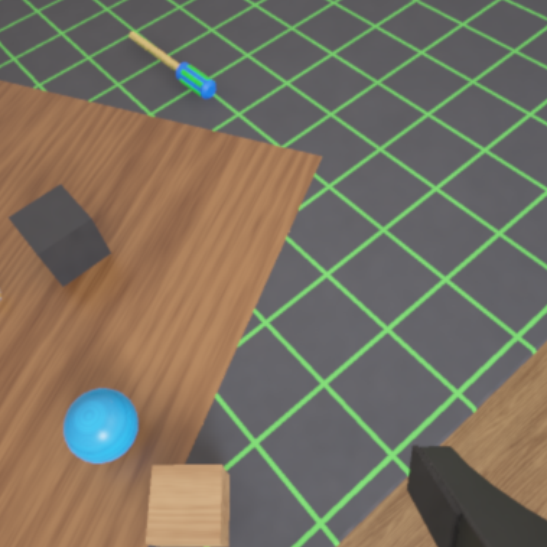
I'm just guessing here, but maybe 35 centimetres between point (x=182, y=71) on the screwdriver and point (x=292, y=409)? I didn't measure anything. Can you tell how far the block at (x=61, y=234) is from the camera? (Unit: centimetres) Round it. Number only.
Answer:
33
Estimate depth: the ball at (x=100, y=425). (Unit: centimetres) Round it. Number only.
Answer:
27
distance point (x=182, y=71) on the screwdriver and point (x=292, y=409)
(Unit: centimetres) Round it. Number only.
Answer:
32
